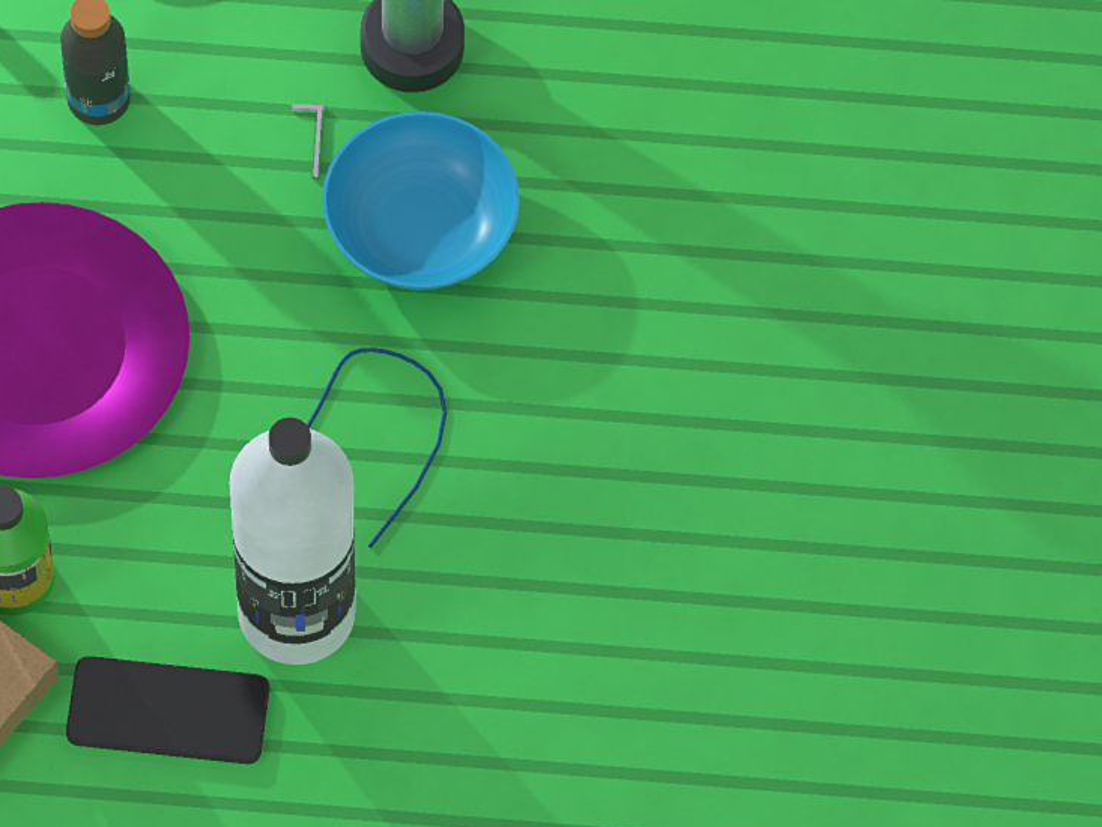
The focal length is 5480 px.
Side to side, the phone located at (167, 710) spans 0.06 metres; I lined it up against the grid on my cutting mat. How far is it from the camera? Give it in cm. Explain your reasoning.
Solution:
Real span = 6.0 cm (as stated)
Edges: (163, 753), (172, 665)
Span in pixels = √((172 - 163)² + (753 - 665)²) = 88 px
Depth = focal length · real span / span in pixels = 5480 · 6.0 / 88 = 373.6 cm
